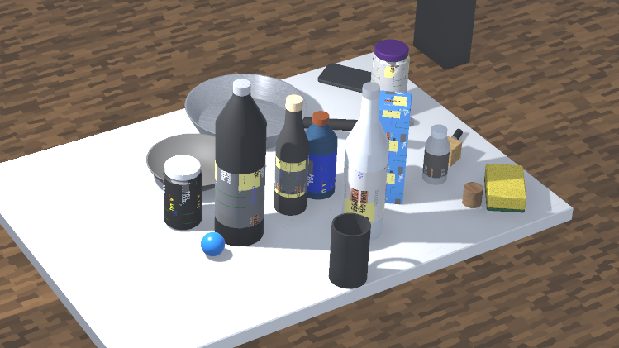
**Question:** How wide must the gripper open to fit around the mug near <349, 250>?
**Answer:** Around 0.07 m across.

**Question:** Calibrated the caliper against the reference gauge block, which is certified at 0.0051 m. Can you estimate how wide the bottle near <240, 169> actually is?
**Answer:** Maybe 0.09 m.

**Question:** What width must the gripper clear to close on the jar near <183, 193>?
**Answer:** It's about 0.07 m across.

